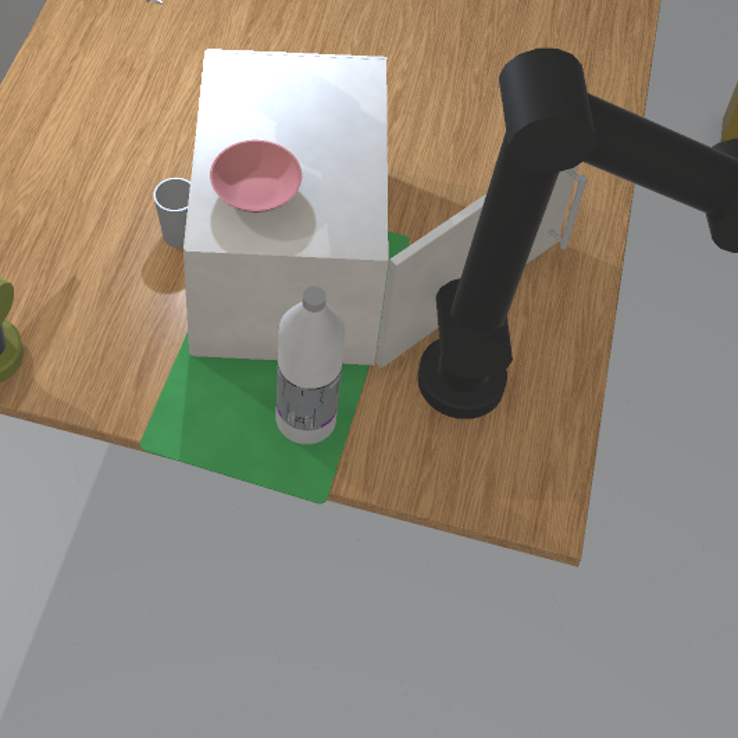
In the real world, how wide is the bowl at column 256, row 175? 0.13 m
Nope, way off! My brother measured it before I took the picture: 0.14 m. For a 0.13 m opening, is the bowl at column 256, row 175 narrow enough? no
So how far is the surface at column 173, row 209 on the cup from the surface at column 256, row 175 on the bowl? 0.32 m
